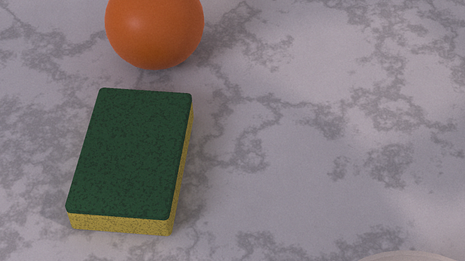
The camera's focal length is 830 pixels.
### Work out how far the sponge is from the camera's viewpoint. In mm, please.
535 mm

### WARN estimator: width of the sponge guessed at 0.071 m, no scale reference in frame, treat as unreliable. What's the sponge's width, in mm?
67 mm

